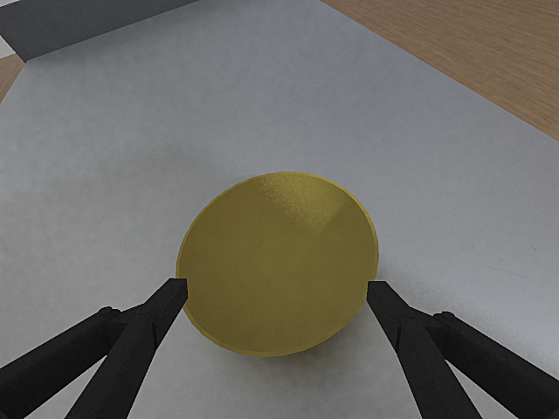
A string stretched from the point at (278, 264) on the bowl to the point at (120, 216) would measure 23 centimetres.
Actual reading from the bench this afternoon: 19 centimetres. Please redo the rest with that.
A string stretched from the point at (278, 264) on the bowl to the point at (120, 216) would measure 19 centimetres.
